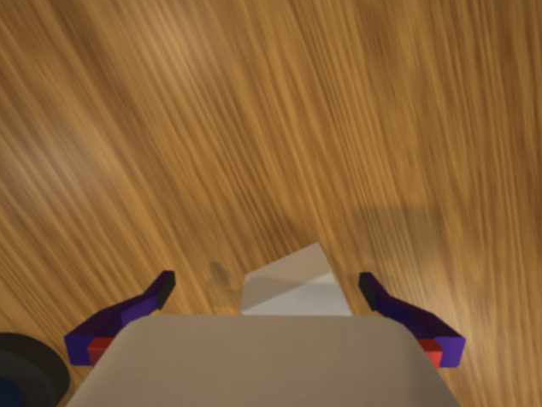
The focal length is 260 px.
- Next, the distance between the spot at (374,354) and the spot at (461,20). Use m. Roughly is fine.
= 0.2
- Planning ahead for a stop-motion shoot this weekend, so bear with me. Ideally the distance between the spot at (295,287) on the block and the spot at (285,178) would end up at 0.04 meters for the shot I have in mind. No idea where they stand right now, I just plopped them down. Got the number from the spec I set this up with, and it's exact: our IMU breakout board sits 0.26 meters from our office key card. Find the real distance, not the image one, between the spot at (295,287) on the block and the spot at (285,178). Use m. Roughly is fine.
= 0.08
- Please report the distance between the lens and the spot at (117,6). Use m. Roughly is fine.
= 0.16
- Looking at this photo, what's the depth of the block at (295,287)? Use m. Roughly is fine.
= 0.17
